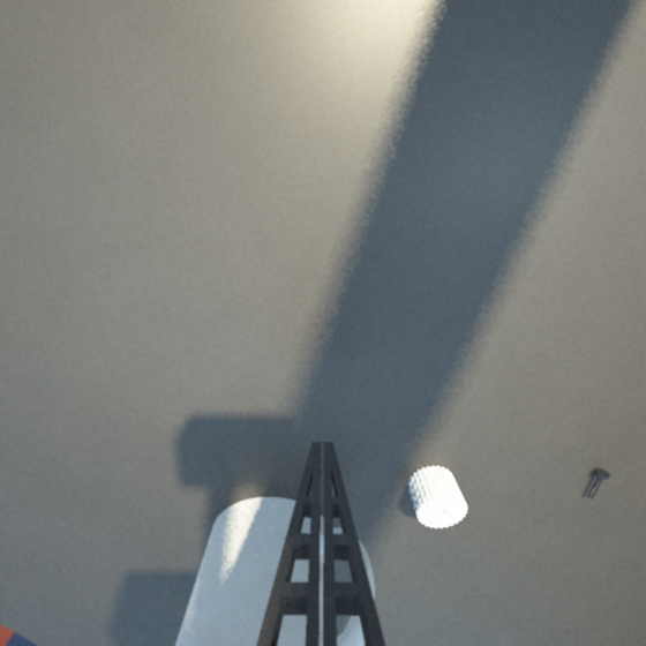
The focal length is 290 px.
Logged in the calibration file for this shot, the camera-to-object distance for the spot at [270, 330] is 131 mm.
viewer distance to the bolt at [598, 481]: 170 mm.
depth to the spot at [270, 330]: 131 mm.
